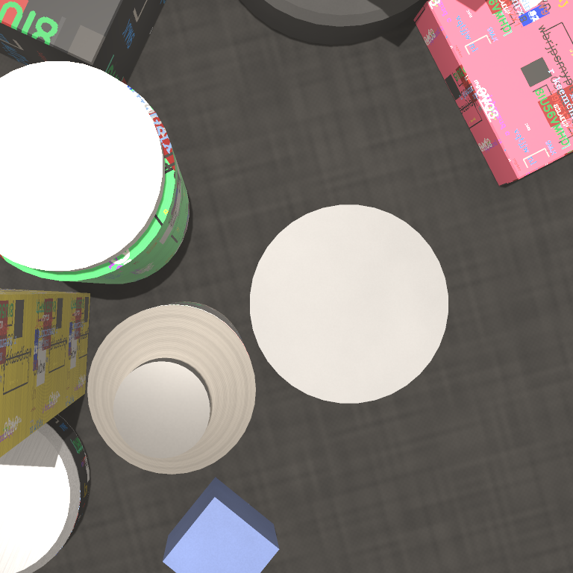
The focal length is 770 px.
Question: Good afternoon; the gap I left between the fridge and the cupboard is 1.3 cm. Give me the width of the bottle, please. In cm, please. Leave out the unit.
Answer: 6.1

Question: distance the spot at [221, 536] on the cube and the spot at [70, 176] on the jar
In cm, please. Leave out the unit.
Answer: 19.2

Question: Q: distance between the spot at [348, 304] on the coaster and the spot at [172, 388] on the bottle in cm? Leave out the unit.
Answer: 17.6

